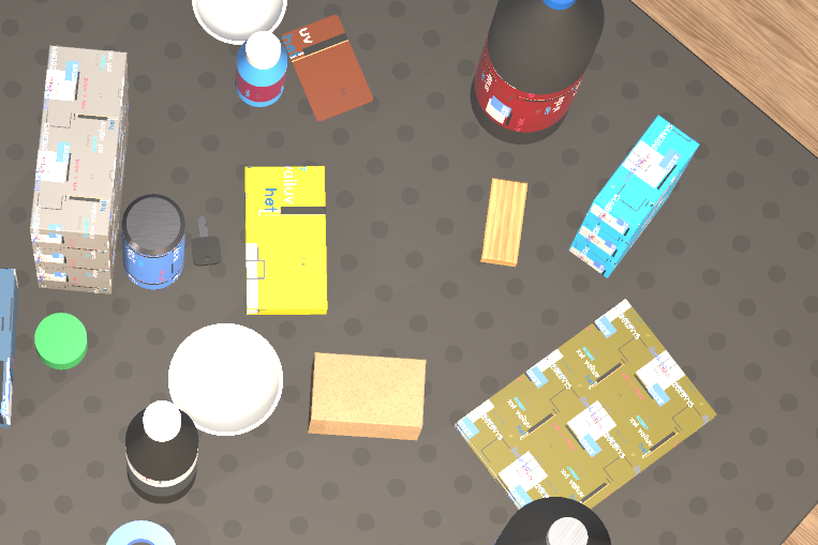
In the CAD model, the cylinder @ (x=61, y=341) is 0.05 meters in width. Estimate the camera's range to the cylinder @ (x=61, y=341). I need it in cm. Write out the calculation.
Real size = 5.0 cm, as given
Edges: (34, 341), (87, 341)
Apparent size = 87 - 34 = 53 px
Focal length ≈ 3360 px
Distance from the camera = focal length × real size / apparent size = 3360 × 5.0 / 53 = 317.0 cm
